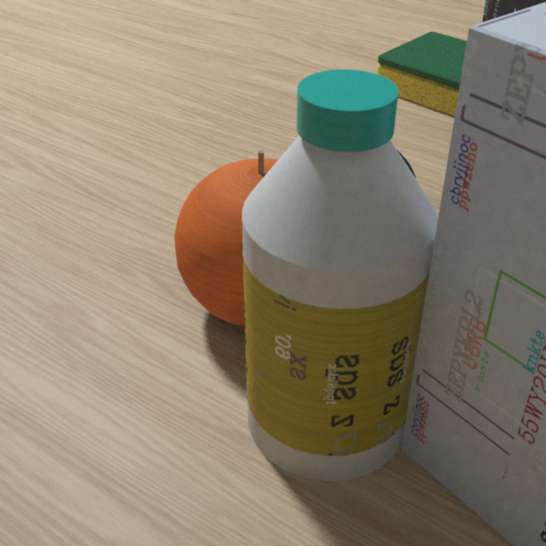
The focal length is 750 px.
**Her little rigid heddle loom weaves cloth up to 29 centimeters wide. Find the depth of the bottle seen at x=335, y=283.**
22.6 centimeters

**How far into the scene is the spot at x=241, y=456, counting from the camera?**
29.3 centimeters

